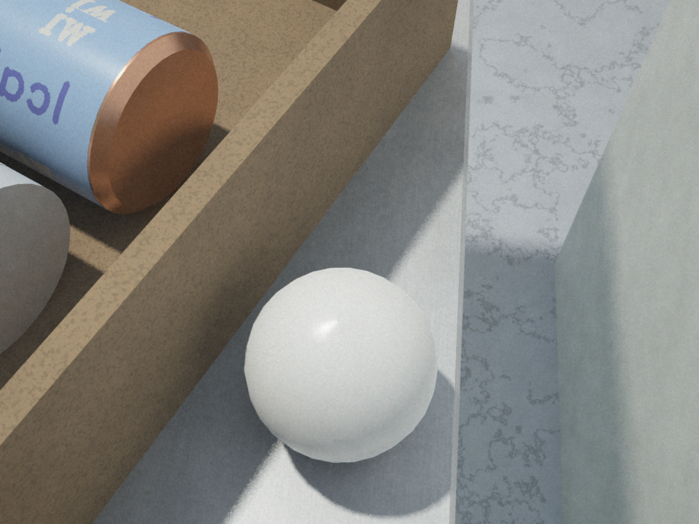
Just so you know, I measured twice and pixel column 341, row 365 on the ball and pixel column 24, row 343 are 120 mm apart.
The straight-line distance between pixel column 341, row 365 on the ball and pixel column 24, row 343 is 120 mm.
